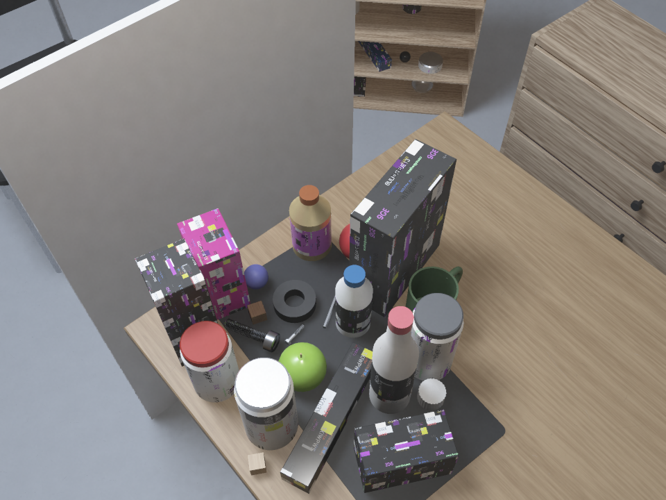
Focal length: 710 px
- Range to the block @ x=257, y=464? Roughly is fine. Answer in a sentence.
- The block @ x=257, y=464 has a depth from the camera of 95 cm.
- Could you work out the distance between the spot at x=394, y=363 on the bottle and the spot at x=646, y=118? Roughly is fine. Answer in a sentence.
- From the spot at x=394, y=363 on the bottle to the spot at x=646, y=118 it is 106 cm.
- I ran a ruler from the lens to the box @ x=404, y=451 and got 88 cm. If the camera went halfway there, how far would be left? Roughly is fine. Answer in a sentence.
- It works out to 44 cm.
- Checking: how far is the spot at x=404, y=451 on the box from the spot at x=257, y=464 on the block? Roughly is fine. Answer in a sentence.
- Between the spot at x=404, y=451 on the box and the spot at x=257, y=464 on the block, the distance is 20 cm.
